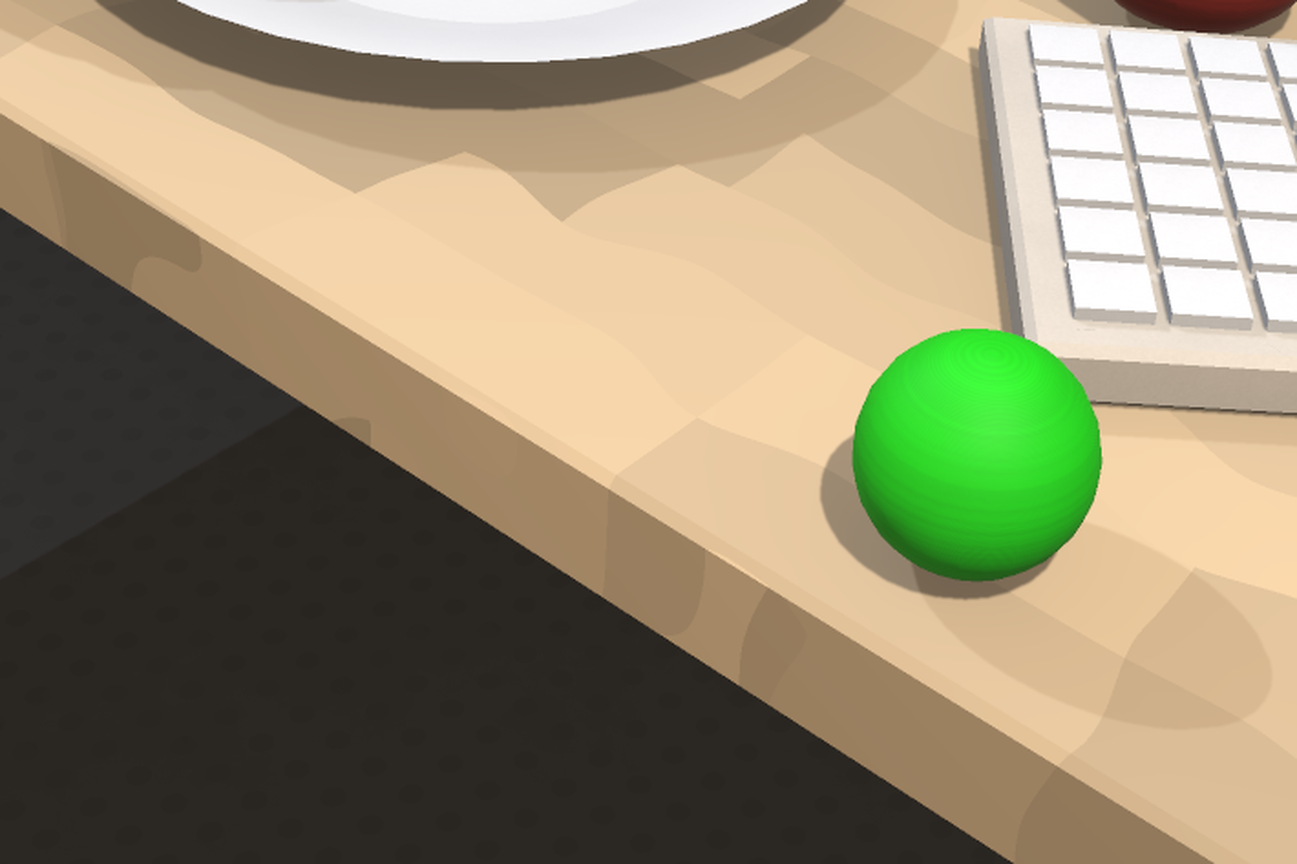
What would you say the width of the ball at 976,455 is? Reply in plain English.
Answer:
Edge to edge, the ball at 976,455 spans 4.1 centimeters.
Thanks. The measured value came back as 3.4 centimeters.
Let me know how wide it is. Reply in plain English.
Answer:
For the ball at 976,455, the width is 3.4 centimeters.
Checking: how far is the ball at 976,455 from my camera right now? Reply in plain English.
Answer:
The camera sees the ball at 976,455 at a depth of 31.3 centimeters.
